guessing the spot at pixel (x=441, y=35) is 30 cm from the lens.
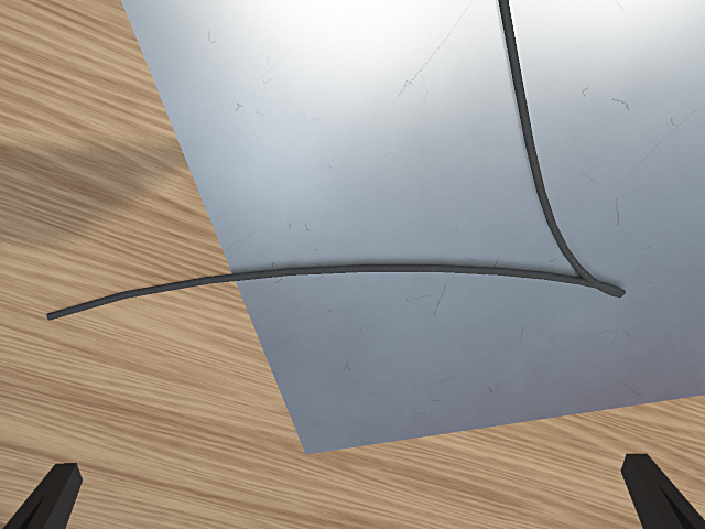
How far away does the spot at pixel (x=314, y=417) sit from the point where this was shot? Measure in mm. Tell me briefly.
The depth is 408 mm.
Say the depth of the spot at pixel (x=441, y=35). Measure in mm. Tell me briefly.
Around 276 mm.
